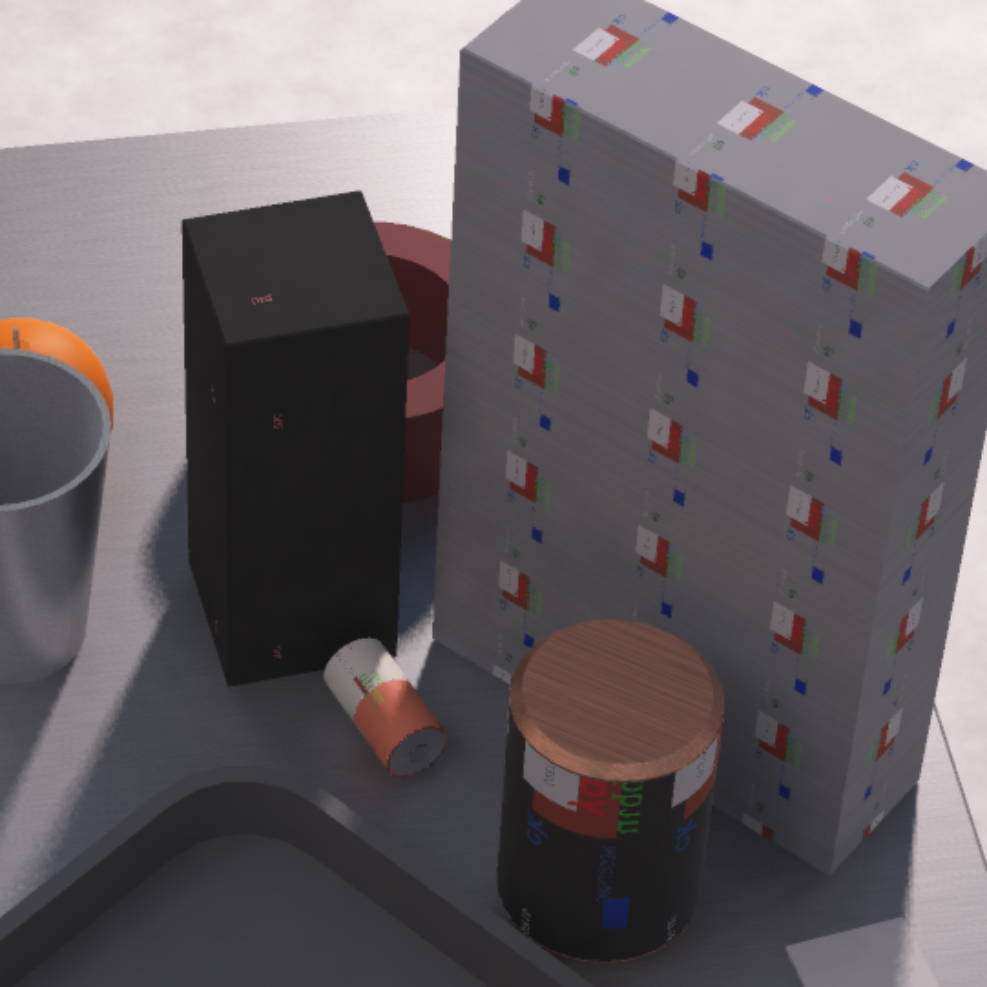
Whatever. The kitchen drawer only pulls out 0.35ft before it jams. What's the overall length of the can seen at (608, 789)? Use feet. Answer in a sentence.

My estimate is 0.4ft.

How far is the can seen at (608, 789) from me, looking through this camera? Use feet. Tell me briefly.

About 4.5ft from the camera.

